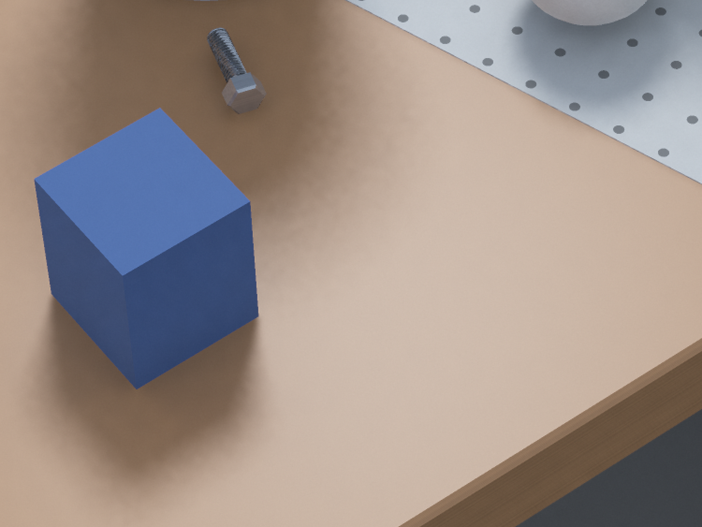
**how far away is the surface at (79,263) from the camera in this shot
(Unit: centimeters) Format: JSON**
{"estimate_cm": 80.9}

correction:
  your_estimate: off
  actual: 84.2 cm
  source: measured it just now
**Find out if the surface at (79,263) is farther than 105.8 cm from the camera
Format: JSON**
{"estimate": false}

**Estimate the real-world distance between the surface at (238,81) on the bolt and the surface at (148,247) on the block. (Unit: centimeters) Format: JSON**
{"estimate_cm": 9.6}

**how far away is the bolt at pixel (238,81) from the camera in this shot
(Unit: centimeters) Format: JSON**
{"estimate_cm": 90.6}

